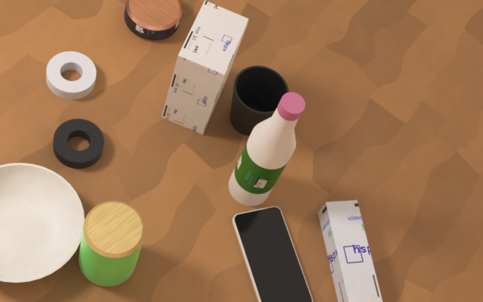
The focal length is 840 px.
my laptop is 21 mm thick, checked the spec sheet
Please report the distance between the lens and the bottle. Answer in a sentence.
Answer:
The distance from the camera to the bottle is 1059 mm.
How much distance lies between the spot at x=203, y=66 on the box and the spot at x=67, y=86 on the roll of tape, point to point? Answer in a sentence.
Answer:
Between the spot at x=203, y=66 on the box and the spot at x=67, y=86 on the roll of tape, the distance is 223 mm.
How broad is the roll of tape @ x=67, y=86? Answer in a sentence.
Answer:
The true width of the roll of tape @ x=67, y=86 is 69 mm.
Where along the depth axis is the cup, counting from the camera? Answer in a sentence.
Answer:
Relative to the camera, the cup sits at a depth of 1244 mm.
